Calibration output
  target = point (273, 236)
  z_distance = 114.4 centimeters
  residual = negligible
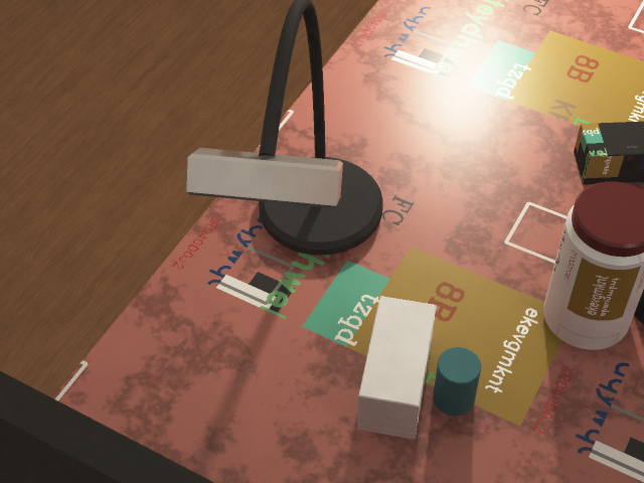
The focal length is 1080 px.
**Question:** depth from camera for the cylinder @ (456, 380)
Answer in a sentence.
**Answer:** The z-distance from the camera to the cylinder @ (456, 380) is 97.1 centimeters.

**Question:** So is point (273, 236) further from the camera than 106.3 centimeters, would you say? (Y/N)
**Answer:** Y

